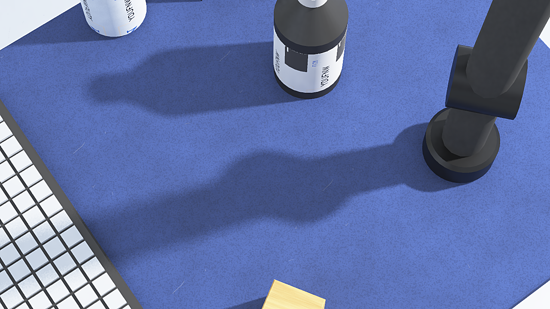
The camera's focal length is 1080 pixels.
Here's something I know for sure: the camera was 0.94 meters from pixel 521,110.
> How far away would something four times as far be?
3.76 meters
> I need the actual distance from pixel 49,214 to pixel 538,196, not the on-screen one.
0.41 meters
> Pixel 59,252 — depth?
0.87 meters
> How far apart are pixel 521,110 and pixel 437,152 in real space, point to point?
0.1 meters
